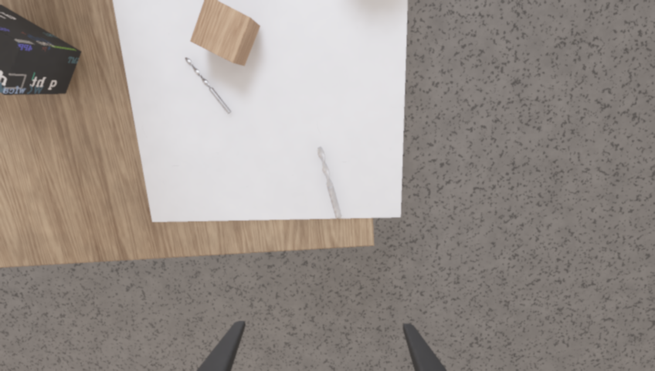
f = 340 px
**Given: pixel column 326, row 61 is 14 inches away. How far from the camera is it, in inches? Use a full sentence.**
Measured from the camera, pixel column 326, row 61 is 14 inches away.

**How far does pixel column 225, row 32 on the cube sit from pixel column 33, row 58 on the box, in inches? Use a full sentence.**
The straight-line distance between pixel column 33, row 58 on the box and pixel column 225, row 32 on the cube is 7 inches.

